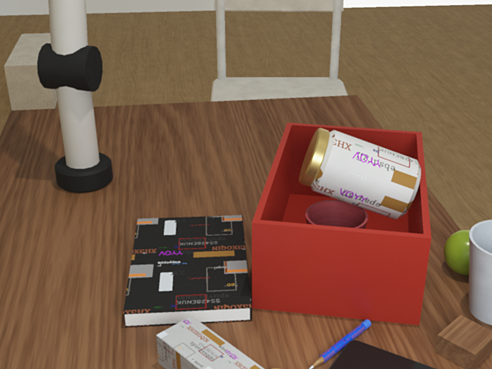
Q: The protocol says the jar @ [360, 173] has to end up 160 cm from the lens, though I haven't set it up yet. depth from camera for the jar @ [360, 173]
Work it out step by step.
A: Physical size ≈ 7.9 cm
Edge pixels: (350, 203), (371, 143)
Apparent size = √((371 - 350)² + (203 - 143)²) = 64 px
Focal length ≈ 700 px
Distance from the camera = focal length × physical size / apparent size = 700 × 7.9 / 64 = 86.4 cm
